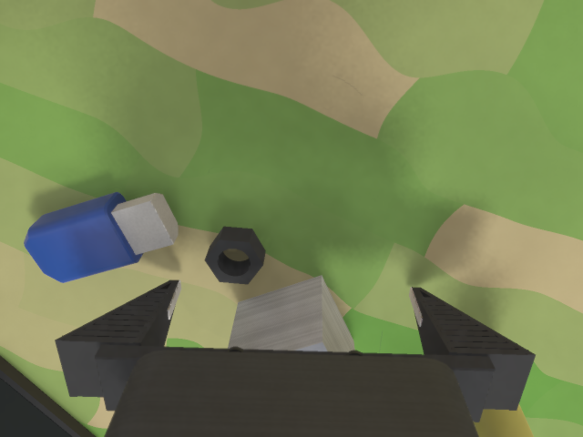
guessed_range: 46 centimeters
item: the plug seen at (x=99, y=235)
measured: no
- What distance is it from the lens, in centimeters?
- 17 centimeters
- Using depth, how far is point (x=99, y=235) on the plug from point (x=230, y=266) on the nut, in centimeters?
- 5 centimeters
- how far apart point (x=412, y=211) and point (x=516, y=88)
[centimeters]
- 5 centimeters
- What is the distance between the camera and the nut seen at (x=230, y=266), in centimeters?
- 19 centimeters
